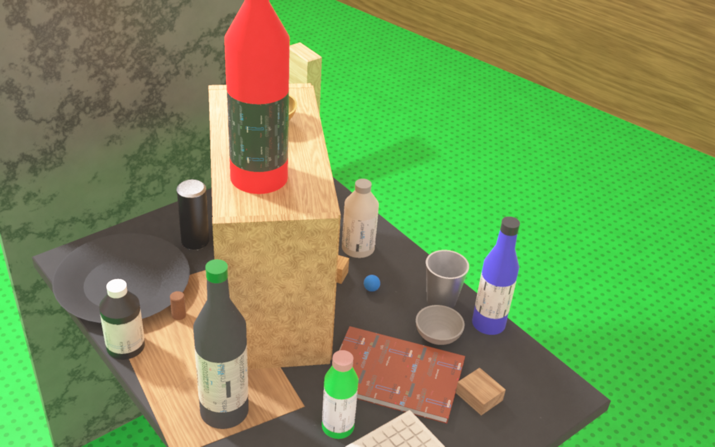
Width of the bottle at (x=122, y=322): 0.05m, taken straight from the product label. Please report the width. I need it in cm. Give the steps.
True size = 5.0 cm (from the question)
No estimate is needed, so the answer is 5.0 cm.
